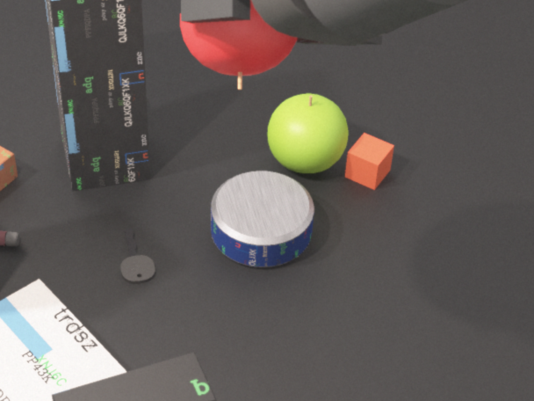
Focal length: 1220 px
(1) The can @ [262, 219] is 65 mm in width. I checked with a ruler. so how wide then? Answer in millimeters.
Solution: 65 mm wide.
